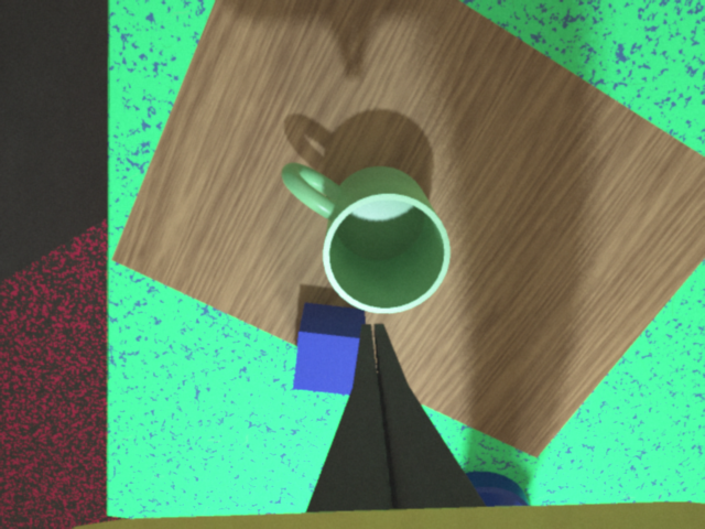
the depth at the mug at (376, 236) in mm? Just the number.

344

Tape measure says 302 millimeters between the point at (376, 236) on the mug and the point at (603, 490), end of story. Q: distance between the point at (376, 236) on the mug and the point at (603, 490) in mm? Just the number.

302

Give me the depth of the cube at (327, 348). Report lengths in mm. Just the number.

330

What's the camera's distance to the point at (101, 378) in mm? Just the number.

1443

